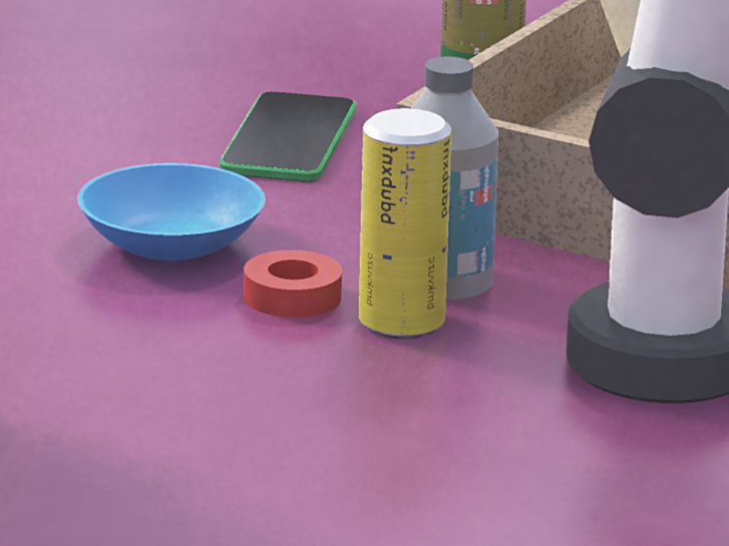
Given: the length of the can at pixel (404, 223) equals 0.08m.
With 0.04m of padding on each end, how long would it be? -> 0.16m
